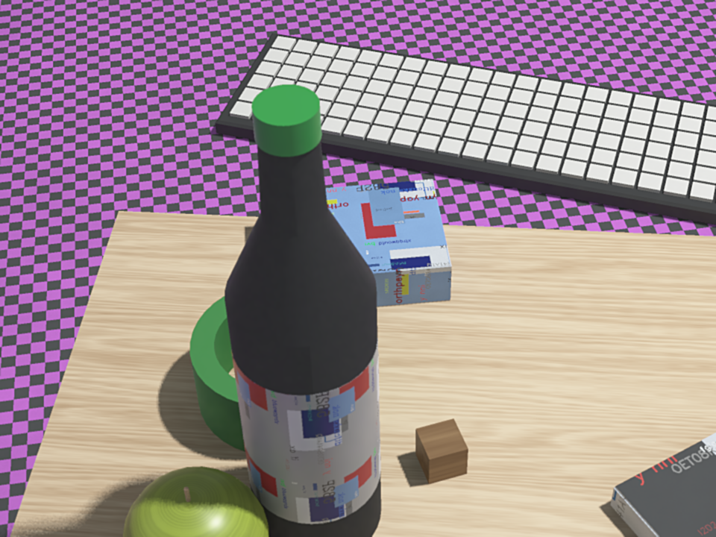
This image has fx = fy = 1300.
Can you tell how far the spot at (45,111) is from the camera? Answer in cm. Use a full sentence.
Seen from the camera, the spot at (45,111) lies at a depth of 106.5 cm.
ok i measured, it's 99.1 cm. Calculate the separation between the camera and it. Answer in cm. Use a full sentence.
Seen from the camera, the spot at (45,111) lies at a depth of 99.1 cm.
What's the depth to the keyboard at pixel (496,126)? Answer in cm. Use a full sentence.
The camera is separated from the keyboard at pixel (496,126) by 94.3 cm.
